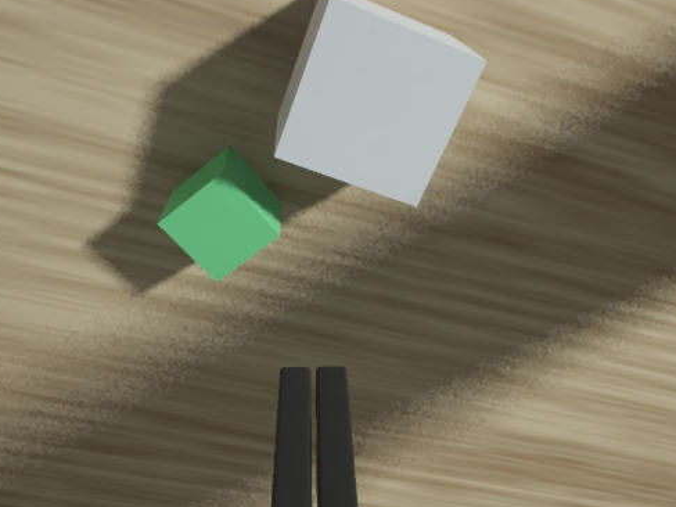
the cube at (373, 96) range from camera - 13.6 centimeters.
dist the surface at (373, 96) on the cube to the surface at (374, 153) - 1.3 centimeters.
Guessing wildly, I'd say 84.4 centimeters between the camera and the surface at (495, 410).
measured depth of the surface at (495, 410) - 22.6 centimeters.
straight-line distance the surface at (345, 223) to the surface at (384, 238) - 1.3 centimeters.
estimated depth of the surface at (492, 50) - 16.8 centimeters.
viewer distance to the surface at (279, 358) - 21 centimeters.
